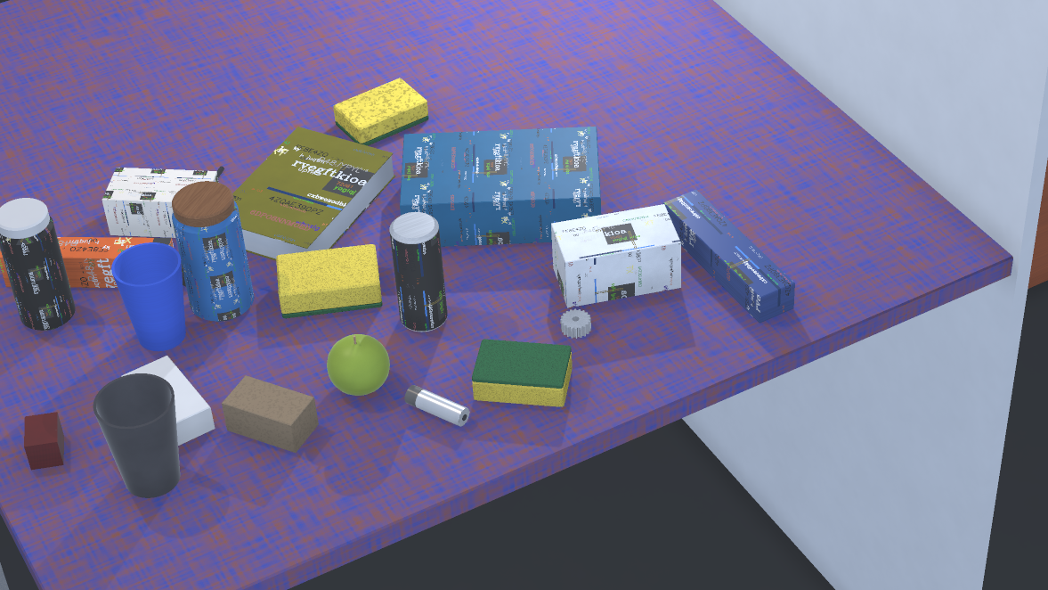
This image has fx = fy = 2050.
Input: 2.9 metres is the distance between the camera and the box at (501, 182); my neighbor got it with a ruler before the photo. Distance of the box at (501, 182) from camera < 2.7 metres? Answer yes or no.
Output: no
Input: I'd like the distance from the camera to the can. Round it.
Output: 2.7 metres
